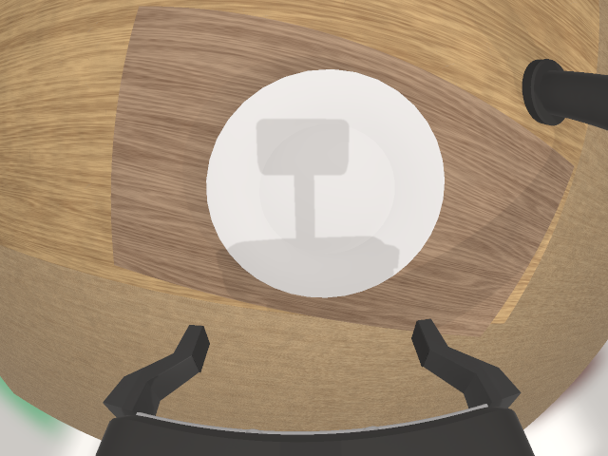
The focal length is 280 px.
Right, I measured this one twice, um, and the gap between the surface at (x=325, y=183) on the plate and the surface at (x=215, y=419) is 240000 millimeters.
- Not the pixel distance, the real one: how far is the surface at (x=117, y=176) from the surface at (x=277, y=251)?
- Estimated: 223 millimeters.
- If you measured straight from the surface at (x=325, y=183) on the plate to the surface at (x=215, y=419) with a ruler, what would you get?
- Roughly 2559 millimeters. The 240000 millimeters figure must have the wrong number or unit.
